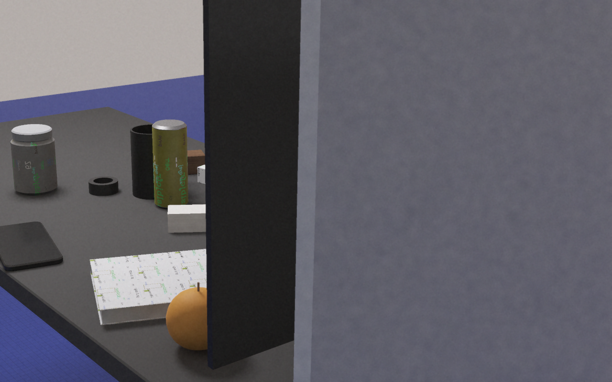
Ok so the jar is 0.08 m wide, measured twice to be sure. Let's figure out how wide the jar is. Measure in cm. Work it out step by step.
True size = 8.0 cm (as stated)
Answer: 8.0 cm
